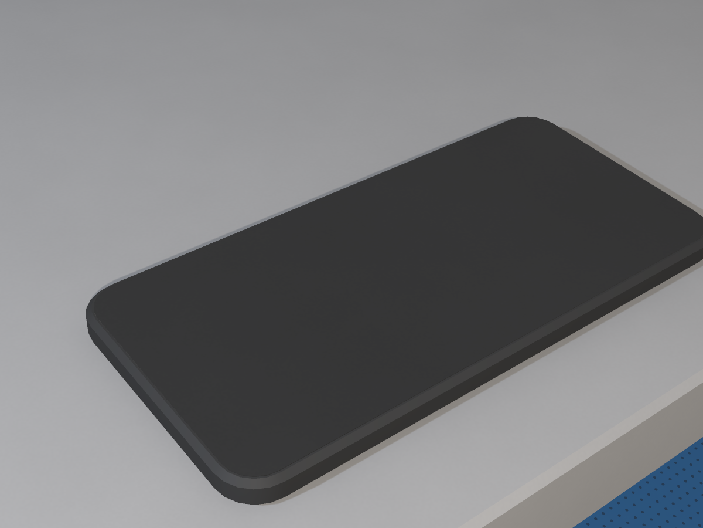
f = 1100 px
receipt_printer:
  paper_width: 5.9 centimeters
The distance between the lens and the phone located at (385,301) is 27 centimeters.
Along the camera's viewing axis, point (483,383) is 25.8 centimeters out.
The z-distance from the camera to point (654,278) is 28.6 centimeters.
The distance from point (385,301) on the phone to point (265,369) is 3.7 centimeters.
